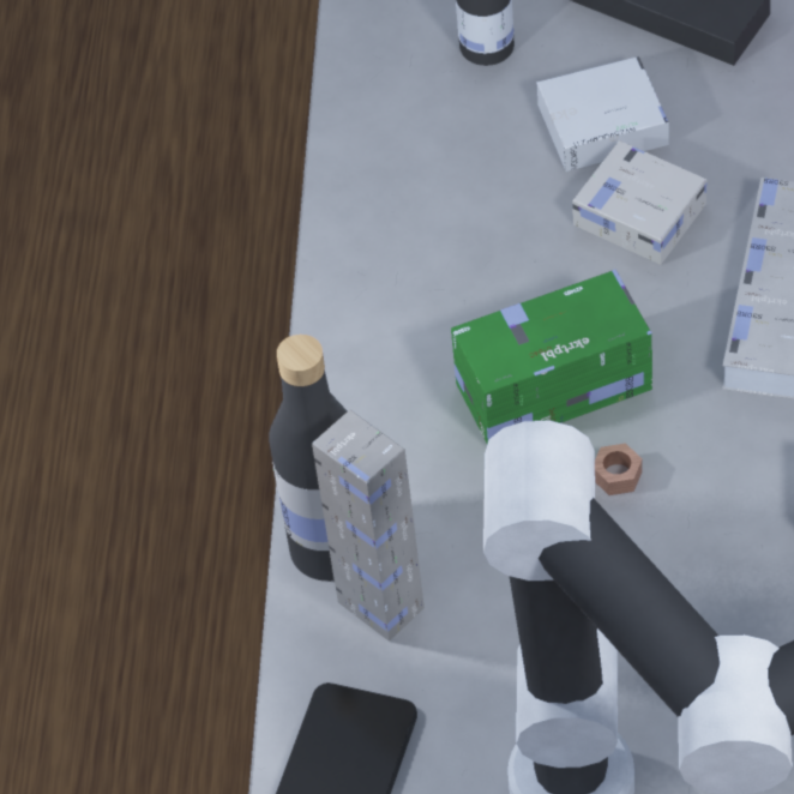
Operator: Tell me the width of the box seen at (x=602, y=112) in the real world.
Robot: 9 centimetres
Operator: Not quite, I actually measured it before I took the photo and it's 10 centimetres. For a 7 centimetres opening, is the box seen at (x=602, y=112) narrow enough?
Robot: No
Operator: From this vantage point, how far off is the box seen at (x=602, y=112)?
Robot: 271 centimetres
